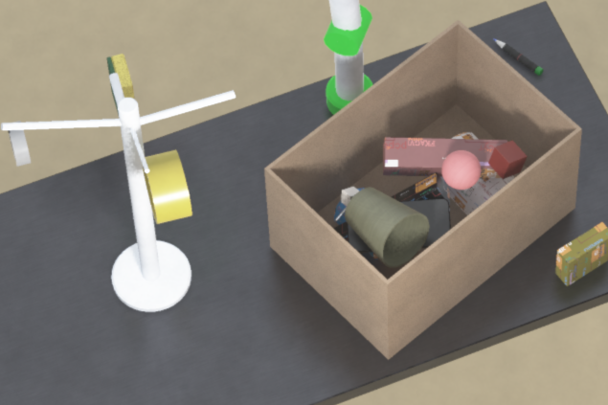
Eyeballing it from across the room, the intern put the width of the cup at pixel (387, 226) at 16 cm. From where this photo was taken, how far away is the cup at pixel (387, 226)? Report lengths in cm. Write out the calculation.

Real span ≈ 7.7 cm
Endpoints: (366, 243), (405, 204)
Span in pixels = √((405 - 366)² + (243 - 204)²) = 55 px
Focal length ≈ 3160 px
Distance = focal length · real span / span in pixels = 3160 · 7.7 / 55 = 442.4 cm
